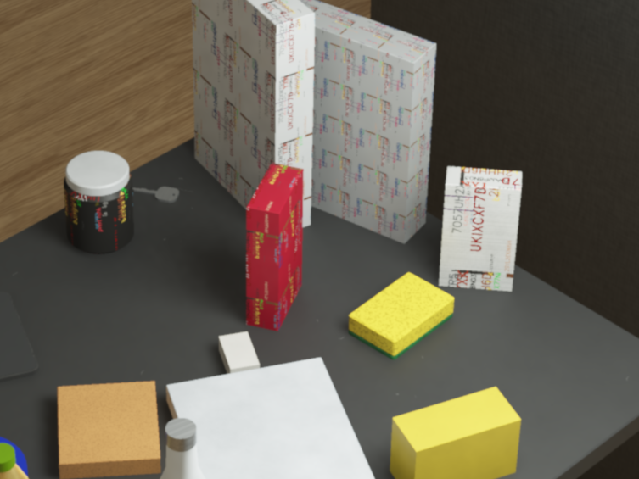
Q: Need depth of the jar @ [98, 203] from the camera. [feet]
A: 9 ft
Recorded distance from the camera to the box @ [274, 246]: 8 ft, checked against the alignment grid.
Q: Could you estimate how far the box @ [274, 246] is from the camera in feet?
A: 8 ft
